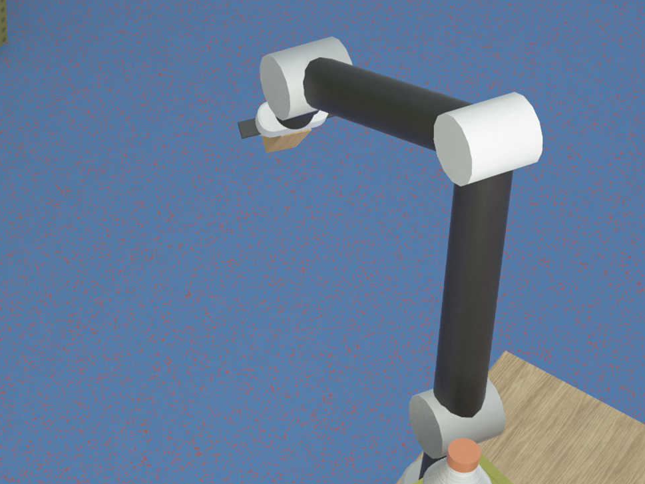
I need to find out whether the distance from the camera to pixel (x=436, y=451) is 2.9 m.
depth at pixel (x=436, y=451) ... 2.29 m.
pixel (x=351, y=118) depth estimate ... 2.2 m.
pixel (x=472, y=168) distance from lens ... 2.01 m.
